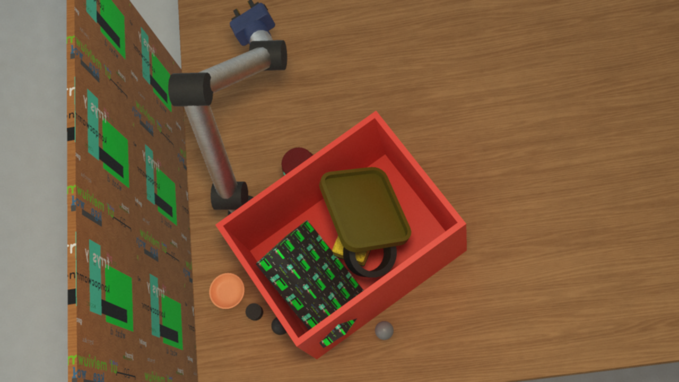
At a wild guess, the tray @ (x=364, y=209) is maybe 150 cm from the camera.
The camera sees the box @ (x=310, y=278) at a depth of 166 cm.
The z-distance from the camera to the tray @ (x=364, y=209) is 171 cm.
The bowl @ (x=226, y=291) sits 187 cm from the camera.
